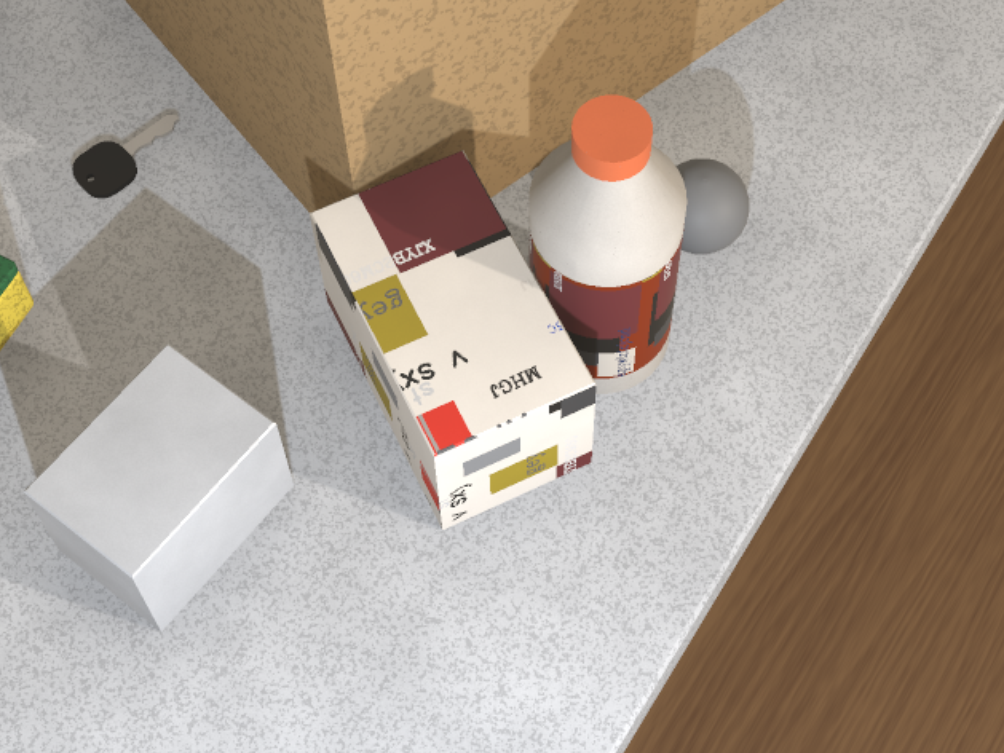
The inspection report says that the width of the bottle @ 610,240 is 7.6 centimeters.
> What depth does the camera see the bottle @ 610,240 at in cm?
92.6
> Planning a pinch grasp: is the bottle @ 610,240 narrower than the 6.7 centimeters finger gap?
No.
